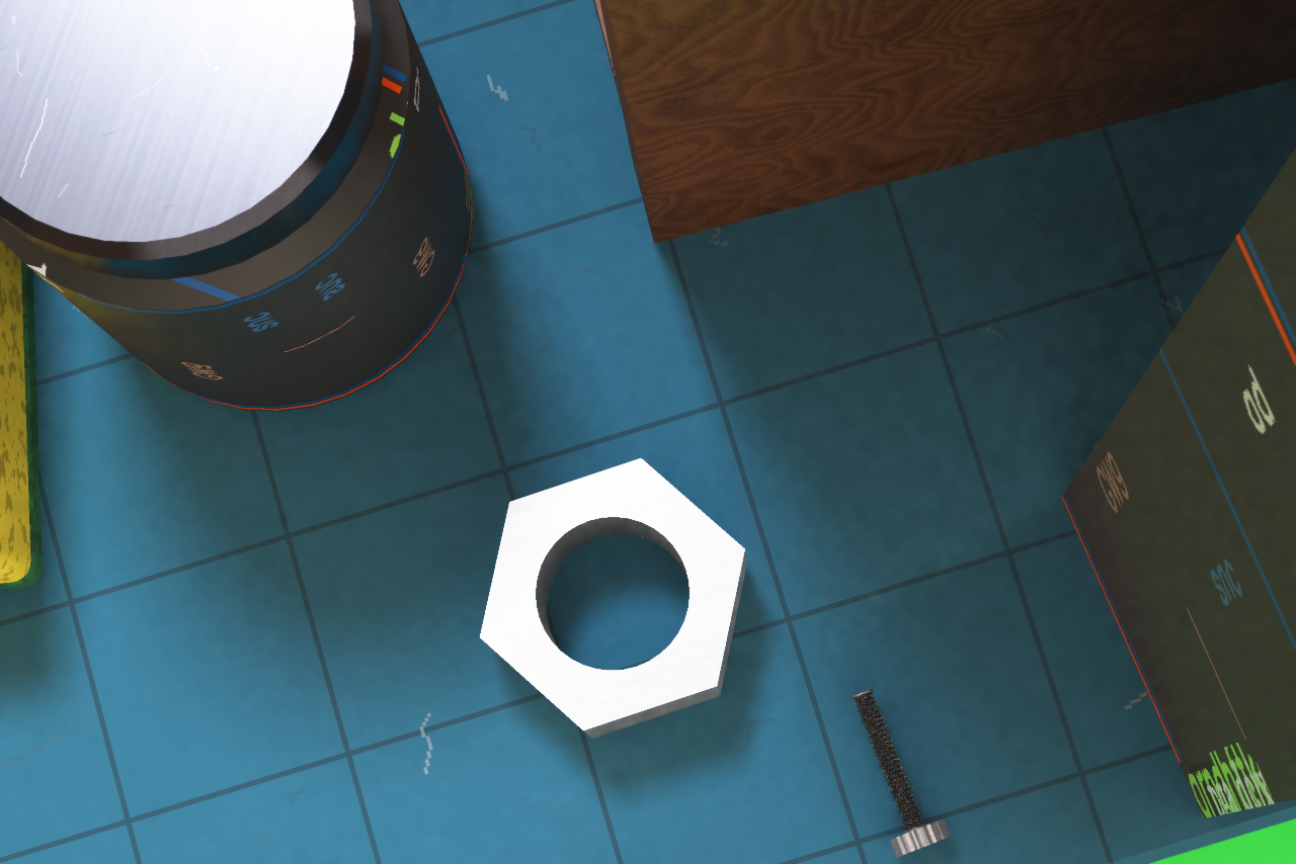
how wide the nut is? Roughly 4.5 centimeters.
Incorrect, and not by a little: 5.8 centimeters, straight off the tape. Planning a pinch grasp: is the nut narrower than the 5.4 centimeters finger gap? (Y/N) N.
